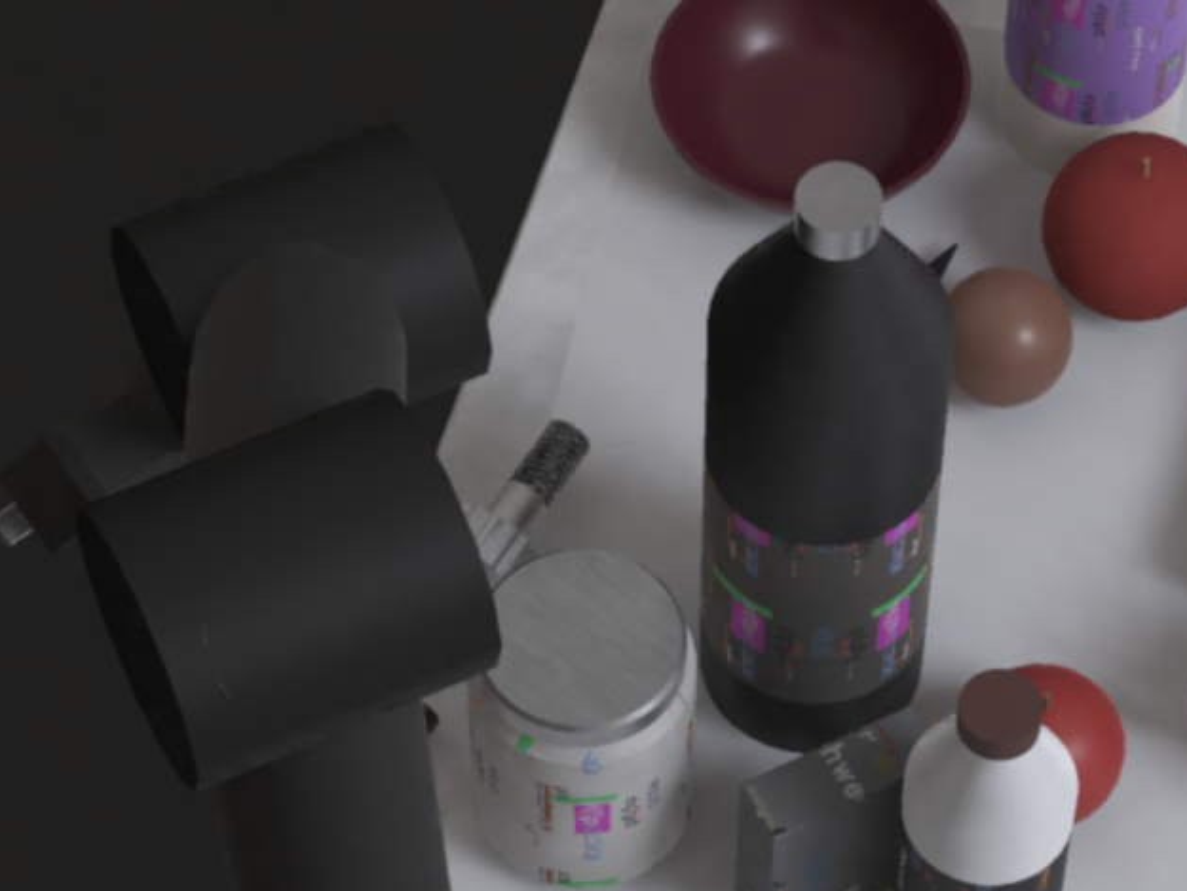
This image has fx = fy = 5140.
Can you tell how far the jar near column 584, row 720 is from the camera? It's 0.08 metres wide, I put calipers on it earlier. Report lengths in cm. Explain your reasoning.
Real size ≈ 8.0 cm (given)
Edge pixels: (470, 719), (694, 719)
Apparent size = 694 − 470 = 224 px
Distance from the camera = focal length × real size ÷ apparent size = 5140 × 8.0 ÷ 224 = 183.6 cm
